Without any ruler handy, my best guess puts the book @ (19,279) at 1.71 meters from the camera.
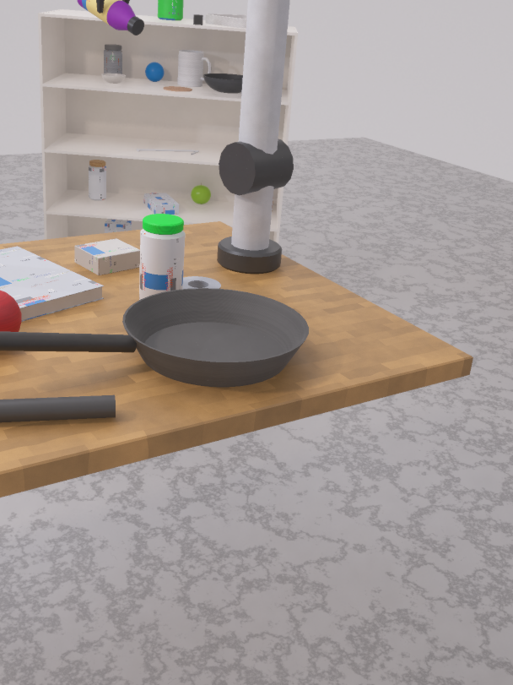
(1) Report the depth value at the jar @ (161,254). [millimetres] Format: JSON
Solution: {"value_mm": 1145}
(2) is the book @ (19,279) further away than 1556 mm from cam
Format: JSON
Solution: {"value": false}
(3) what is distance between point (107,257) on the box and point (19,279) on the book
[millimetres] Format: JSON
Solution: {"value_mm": 156}
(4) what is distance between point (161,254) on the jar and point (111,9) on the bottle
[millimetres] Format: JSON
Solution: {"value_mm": 588}
